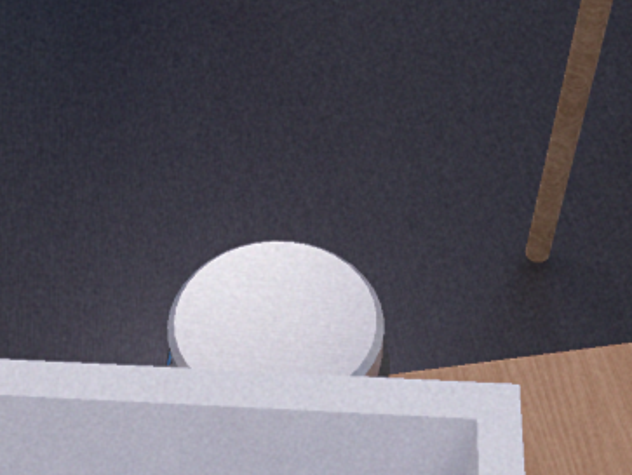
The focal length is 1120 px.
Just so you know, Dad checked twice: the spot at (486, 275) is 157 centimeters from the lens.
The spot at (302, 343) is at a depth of 34 centimeters.
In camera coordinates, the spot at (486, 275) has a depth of 157 centimeters.
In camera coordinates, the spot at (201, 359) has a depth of 34 centimeters.
